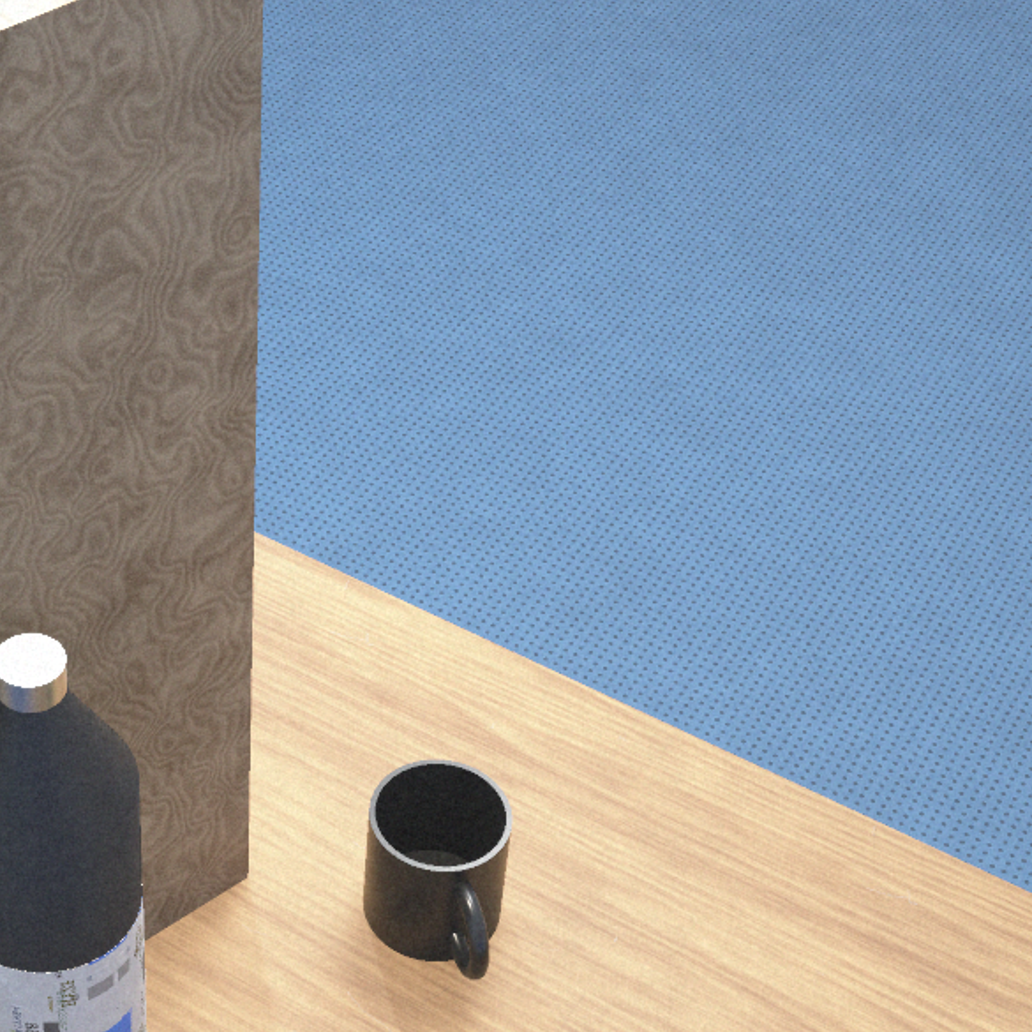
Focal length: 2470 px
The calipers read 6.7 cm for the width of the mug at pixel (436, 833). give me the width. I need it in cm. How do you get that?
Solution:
True size = 6.7 cm (given)
So the width is 6.7 cm.
